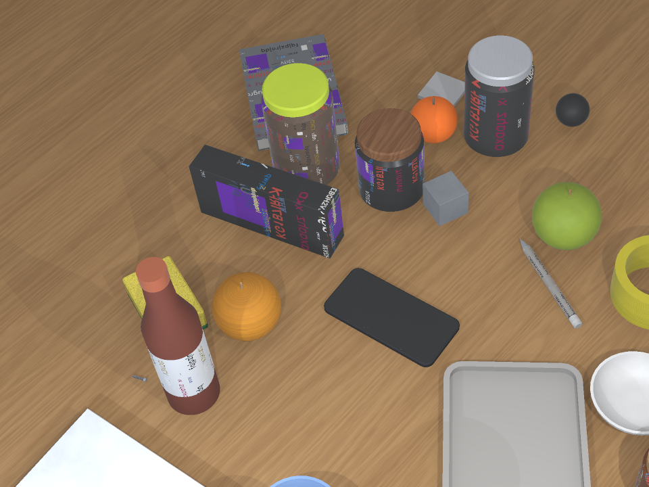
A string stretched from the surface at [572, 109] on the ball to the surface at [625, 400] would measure 39.9cm.
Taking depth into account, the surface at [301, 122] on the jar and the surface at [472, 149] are 24.6cm apart.
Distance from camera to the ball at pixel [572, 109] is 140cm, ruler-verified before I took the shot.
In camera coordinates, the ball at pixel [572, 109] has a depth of 140cm.
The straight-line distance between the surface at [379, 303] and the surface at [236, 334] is 16.8cm.
